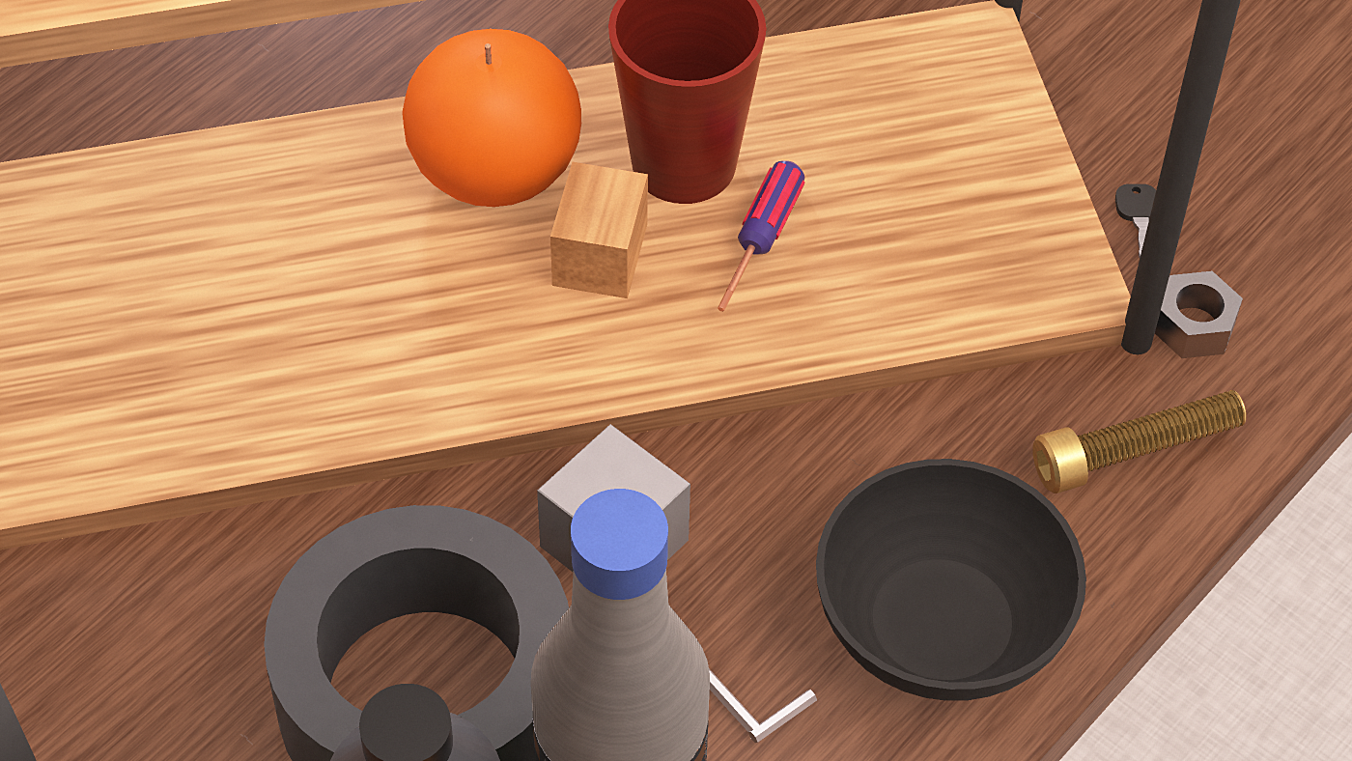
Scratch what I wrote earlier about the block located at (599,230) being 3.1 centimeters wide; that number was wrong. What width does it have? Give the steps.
Depth ≈ 116.1 cm
Edge pixels: (555, 222), (643, 237)
Size in pixels = sqrt((643 - 555)^2 + (237 - 222)^2) = 89 px
Focal length ≈ 2770 px
Actual size = depth * size in pixels / focal length = 116.1 * 89 / 2770 = 3.7 cm
